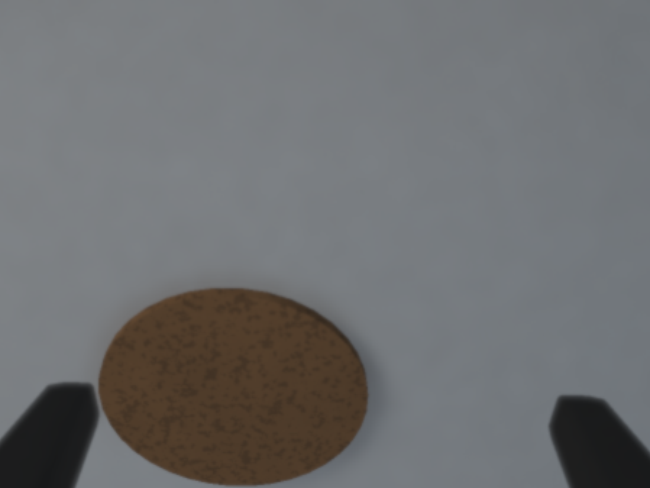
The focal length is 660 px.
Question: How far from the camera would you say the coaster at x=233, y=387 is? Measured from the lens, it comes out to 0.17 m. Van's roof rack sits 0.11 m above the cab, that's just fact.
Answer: 0.17 m

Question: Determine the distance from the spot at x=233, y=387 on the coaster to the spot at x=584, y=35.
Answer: 0.113 m

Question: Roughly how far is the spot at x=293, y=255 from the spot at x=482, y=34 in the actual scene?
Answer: 0.061 m

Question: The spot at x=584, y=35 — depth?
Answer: 0.128 m

